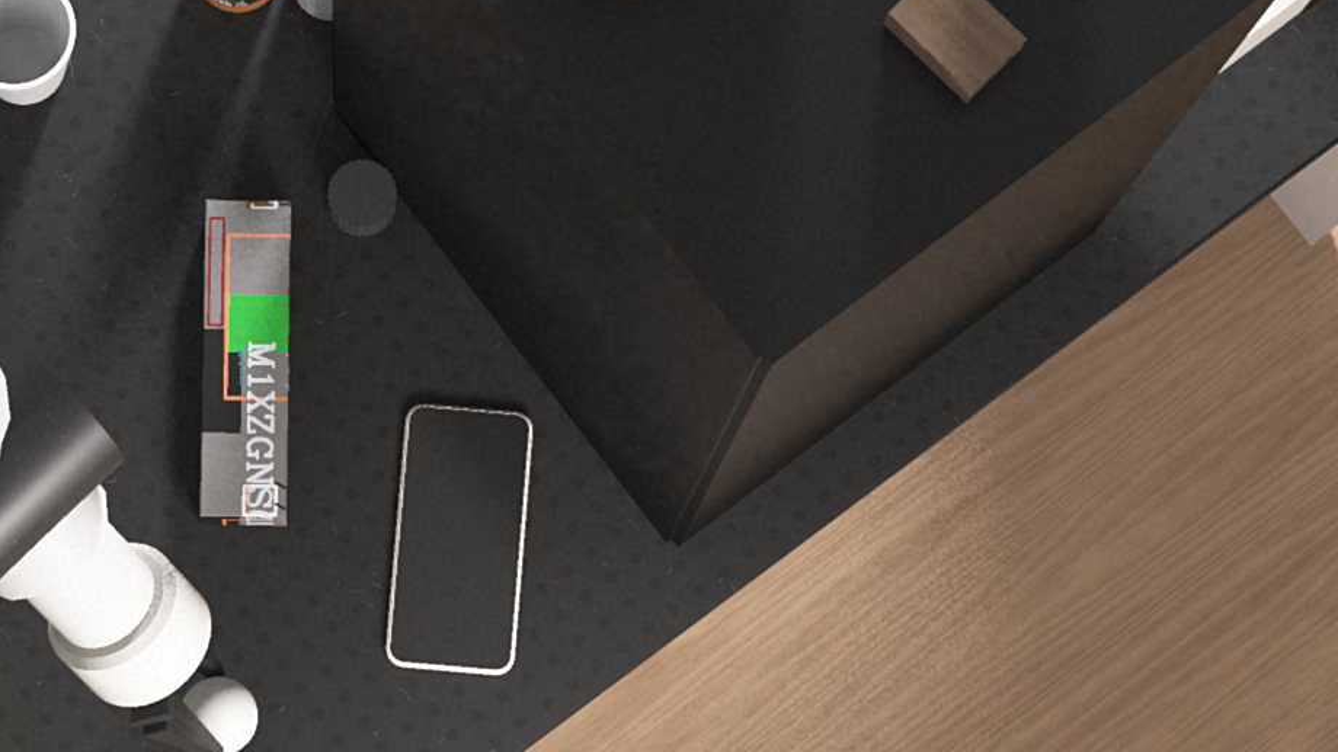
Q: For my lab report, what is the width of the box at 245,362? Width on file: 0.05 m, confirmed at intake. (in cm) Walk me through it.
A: True span = 5.0 cm (as stated)
So the width is 5.0 cm.
